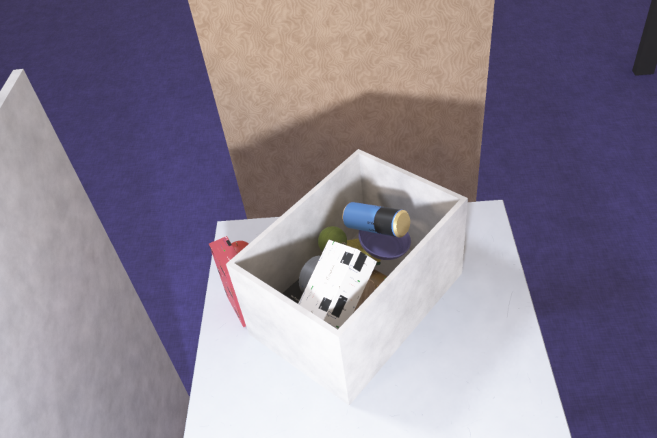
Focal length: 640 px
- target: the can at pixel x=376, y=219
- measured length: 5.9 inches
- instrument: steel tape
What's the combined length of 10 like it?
Going by the figure you gave, it's 59 inches.
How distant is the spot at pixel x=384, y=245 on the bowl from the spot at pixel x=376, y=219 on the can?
I get 4.5 inches.
